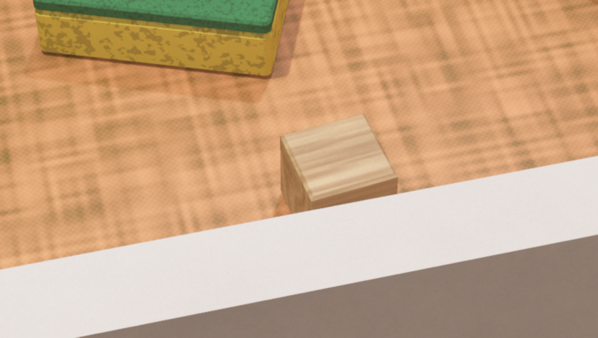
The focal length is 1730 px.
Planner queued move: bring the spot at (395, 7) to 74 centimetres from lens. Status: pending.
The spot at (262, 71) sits 62.9 centimetres from the camera.
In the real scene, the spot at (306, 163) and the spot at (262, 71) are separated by 7.4 centimetres, point to point.
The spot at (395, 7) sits 65.7 centimetres from the camera.
